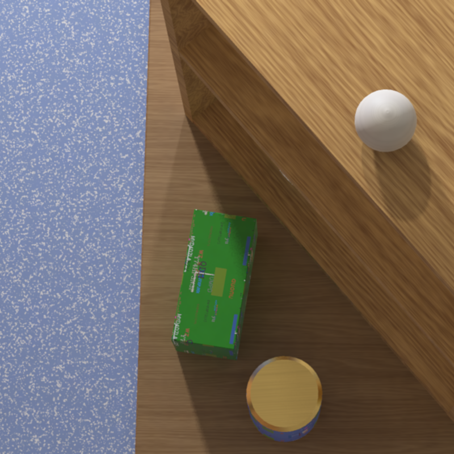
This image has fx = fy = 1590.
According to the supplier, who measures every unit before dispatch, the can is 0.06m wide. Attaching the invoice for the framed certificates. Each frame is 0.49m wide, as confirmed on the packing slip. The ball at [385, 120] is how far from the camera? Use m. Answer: 0.99m
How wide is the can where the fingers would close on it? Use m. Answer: 0.06m
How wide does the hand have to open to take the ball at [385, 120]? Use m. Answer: 0.04m
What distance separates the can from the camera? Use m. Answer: 1.28m
